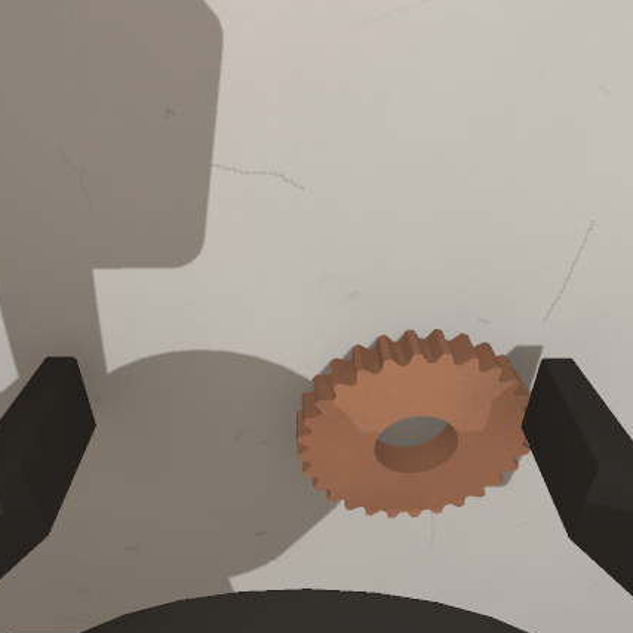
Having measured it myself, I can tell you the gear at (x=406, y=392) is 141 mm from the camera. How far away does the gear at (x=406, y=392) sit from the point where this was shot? The depth is 141 mm.
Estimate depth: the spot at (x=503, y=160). It's 118 mm away.
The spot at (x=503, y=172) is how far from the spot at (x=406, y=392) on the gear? Straight line: 56 mm.
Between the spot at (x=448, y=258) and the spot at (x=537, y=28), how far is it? 49 mm
